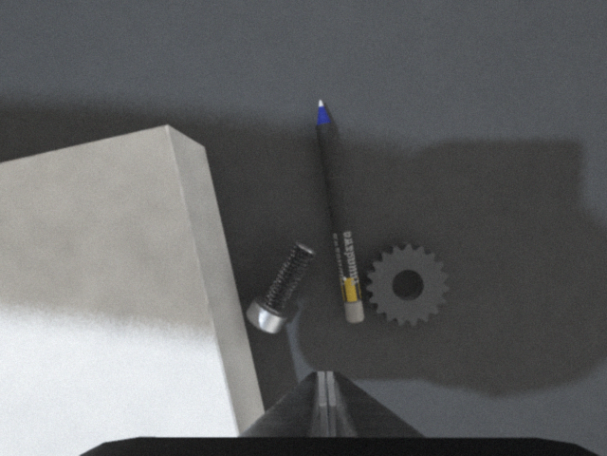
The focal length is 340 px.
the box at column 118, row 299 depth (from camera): 0.128 m
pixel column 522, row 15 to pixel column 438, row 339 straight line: 0.164 m
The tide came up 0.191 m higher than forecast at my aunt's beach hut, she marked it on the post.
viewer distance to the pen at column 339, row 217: 0.161 m
